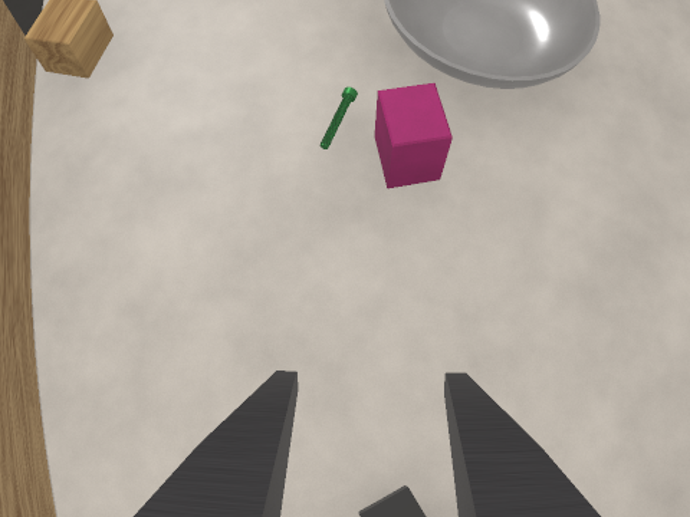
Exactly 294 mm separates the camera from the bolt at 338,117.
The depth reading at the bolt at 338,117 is 294 mm.
